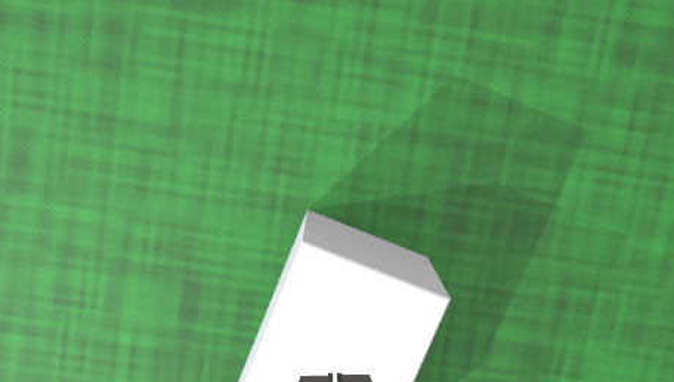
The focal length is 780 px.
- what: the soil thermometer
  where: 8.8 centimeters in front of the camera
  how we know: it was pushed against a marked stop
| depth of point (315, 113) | 33 centimeters. |
